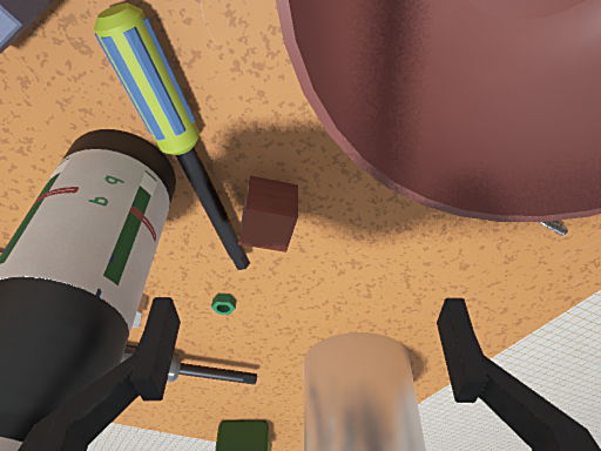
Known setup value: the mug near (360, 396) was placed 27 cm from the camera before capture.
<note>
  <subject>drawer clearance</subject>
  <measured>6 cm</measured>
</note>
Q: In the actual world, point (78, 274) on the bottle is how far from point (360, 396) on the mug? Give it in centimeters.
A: 18.9
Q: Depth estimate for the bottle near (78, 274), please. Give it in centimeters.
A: 14
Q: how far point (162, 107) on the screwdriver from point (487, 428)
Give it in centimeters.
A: 277.2
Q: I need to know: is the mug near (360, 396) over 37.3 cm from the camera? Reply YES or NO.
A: NO
